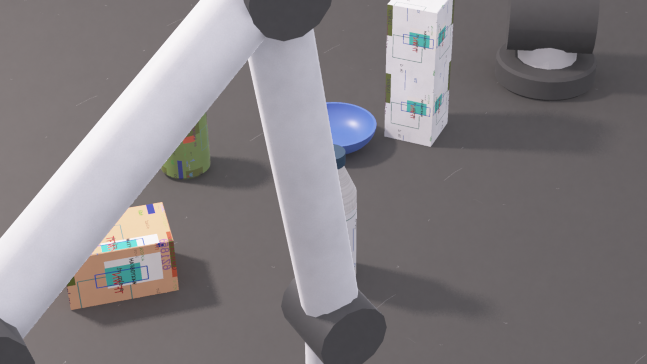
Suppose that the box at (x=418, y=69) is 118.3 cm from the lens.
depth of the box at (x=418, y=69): 118.3 cm
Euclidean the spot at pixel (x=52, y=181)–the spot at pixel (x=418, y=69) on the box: 68.9 cm
